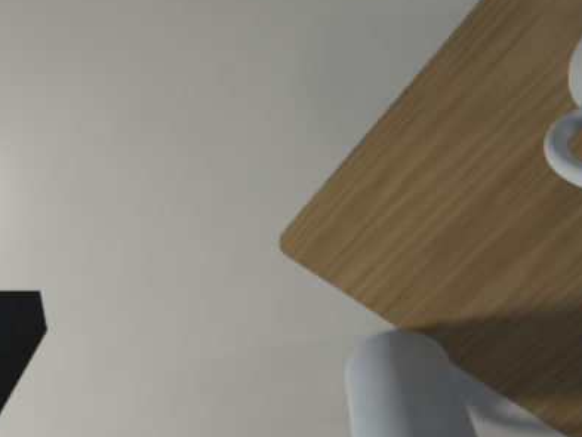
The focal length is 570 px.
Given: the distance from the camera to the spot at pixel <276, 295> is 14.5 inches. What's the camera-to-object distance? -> I'll go with the given 14.5 inches.
